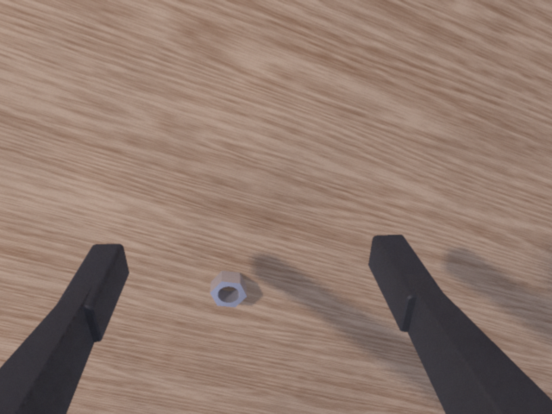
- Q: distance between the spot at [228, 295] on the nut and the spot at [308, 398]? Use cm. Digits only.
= 11
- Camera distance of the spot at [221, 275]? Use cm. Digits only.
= 19
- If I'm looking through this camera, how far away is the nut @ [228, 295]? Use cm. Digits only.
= 19
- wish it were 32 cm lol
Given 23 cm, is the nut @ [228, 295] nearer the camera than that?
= yep
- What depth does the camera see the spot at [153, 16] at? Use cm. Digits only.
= 13
